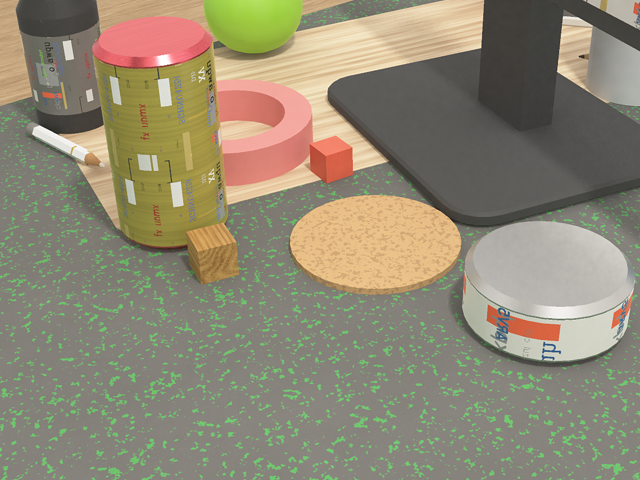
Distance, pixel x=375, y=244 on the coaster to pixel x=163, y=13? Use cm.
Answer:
Approx. 221.8 cm
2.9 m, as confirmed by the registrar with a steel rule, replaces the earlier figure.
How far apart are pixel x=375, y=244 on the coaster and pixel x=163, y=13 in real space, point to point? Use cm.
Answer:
290 cm
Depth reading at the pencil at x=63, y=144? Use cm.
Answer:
Approx. 92.4 cm
